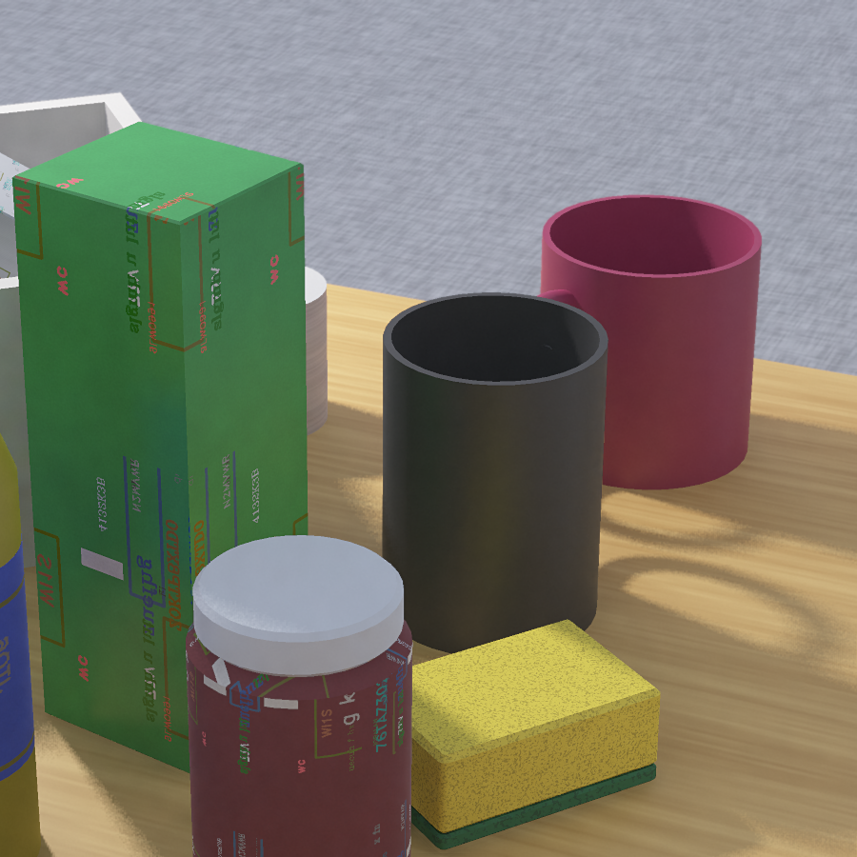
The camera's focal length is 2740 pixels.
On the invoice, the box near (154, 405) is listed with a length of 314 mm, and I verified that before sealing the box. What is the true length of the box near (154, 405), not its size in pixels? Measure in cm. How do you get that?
Actual size ≈ 31.4 cm (as stated)
So the length is 31.4 cm.
